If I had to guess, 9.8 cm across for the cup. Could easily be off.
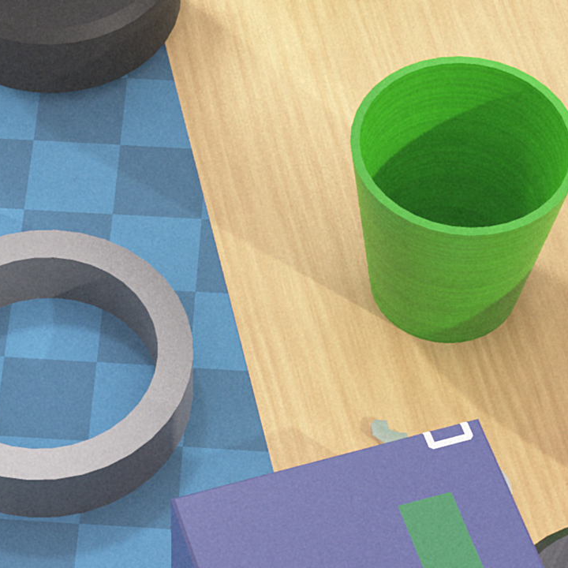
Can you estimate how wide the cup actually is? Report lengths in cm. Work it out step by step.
Distance from the camera ≈ 78.0 cm
Opposite edges: (351, 148), (545, 240)
Apparent span = √((545 − 351)² + (240 − 148)²) = 215 px
Focal length ≈ 2430 px
Actual span = distance from the camera × apparent span ÷ focal length = 78.0 × 215 ÷ 2430 = 6.9 cm
